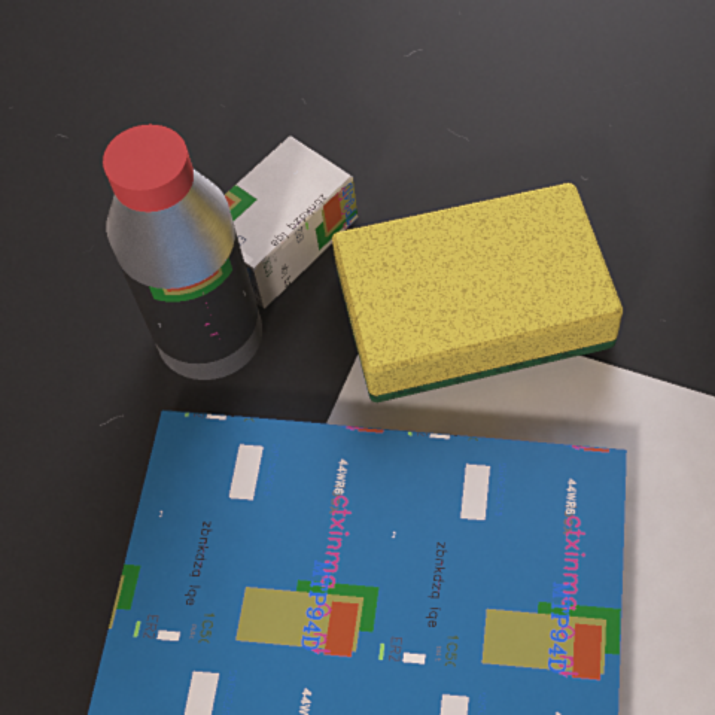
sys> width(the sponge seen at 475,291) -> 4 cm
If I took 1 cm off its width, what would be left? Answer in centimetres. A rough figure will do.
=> 3
